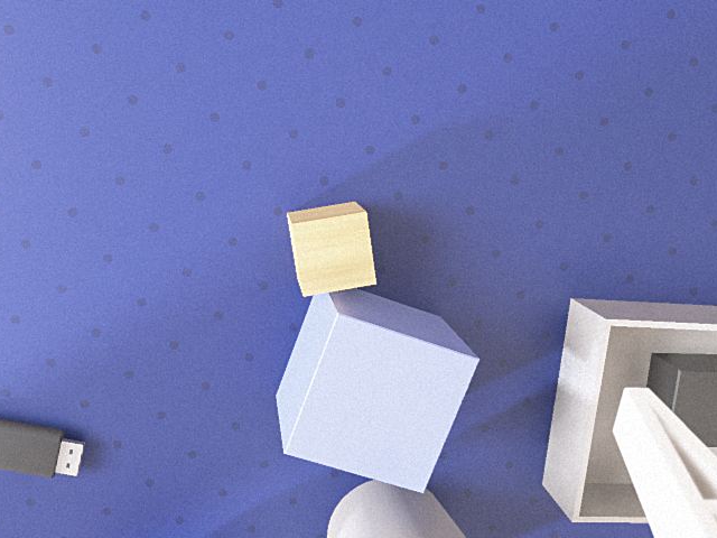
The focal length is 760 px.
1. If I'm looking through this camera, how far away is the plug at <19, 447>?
Approximately 30 cm.
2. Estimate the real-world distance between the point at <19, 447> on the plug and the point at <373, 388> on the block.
Approximately 14.8 cm.
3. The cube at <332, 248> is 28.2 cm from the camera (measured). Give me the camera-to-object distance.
28.2 cm.
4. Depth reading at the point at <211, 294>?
Approximately 30.7 cm.
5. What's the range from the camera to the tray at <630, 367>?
Approximately 34.1 cm.
